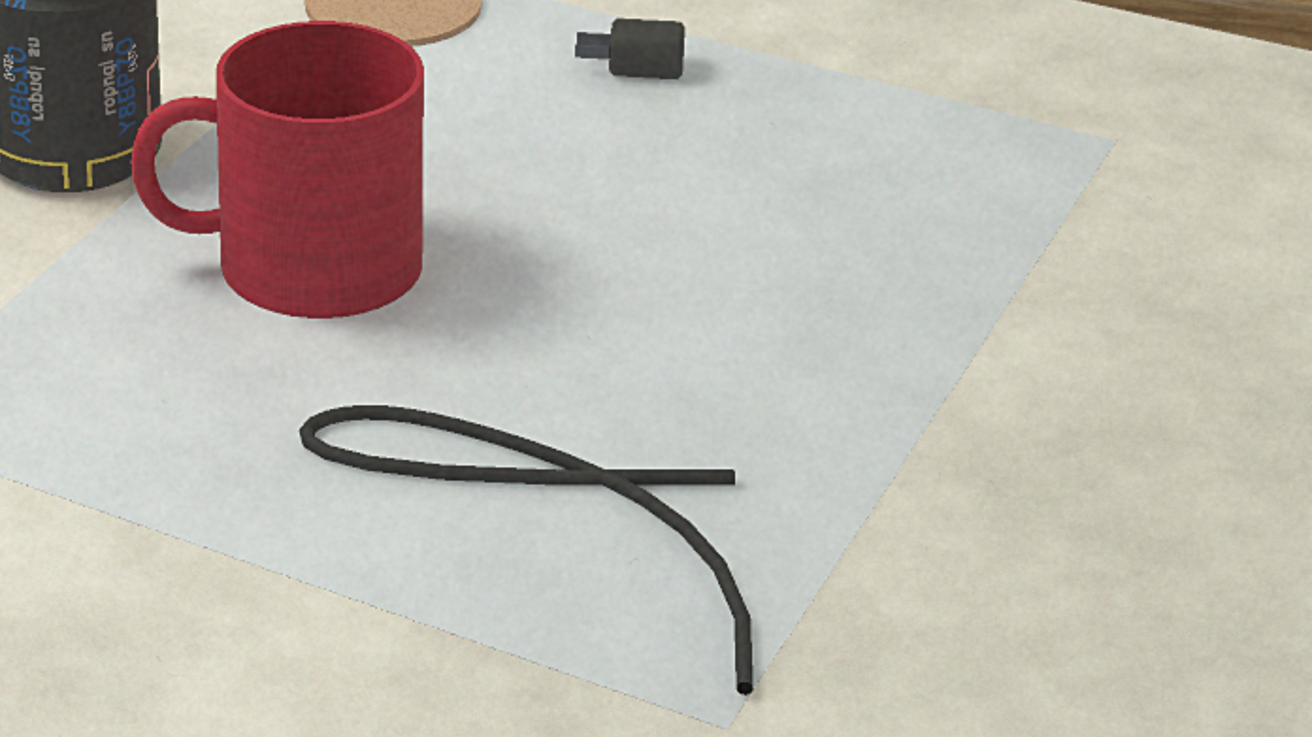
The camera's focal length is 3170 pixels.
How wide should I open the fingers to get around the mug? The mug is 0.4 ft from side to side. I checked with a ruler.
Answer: From what you told me, 0.4 ft.
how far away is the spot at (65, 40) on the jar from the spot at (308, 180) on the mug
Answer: 0.5 ft
